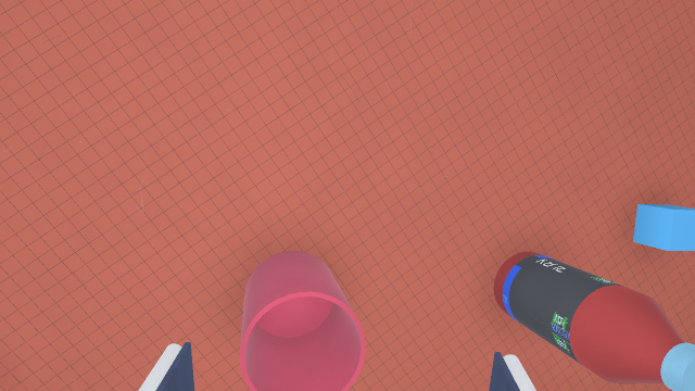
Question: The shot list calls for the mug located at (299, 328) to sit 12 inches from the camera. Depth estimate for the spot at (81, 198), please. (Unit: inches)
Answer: 12.7 inches.

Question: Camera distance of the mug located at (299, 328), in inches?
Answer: 14.3 inches.

